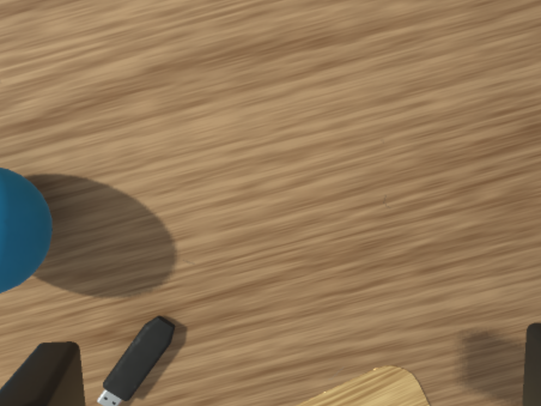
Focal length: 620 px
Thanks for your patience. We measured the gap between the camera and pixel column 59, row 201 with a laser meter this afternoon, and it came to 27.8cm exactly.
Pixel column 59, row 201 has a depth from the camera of 27.8cm.
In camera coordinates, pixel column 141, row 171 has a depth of 27.6cm.
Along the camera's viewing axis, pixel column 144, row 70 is 26.5cm out.
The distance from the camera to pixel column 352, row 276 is 29.3cm.
